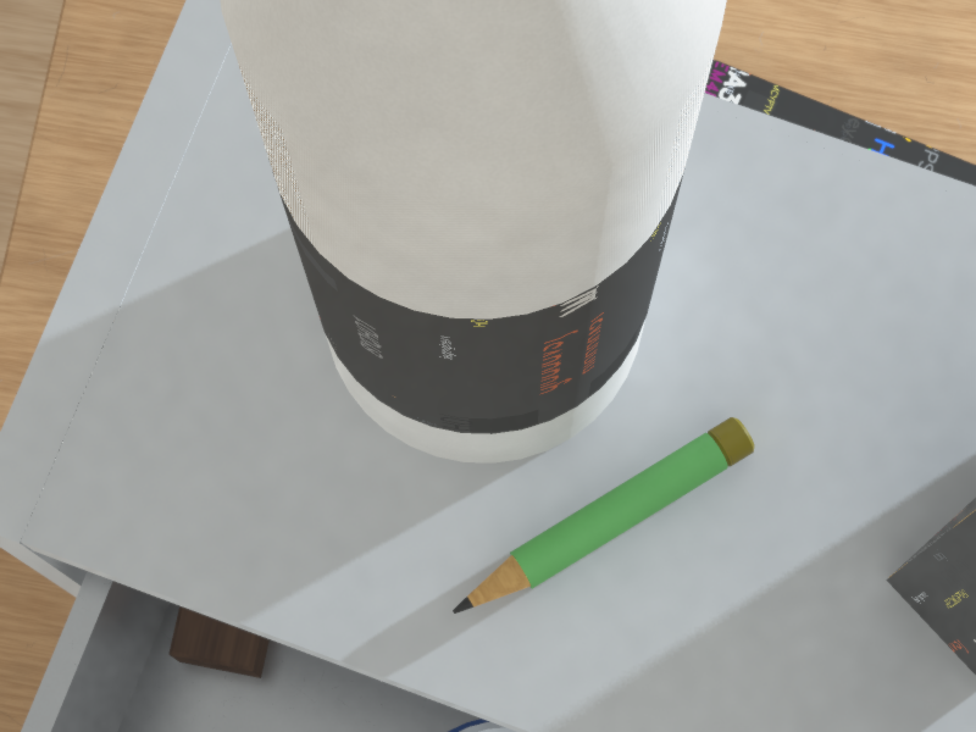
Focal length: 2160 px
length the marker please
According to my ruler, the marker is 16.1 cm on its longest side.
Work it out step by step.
Physical size ≈ 16.1 cm, as given
Answer: 16.1 cm
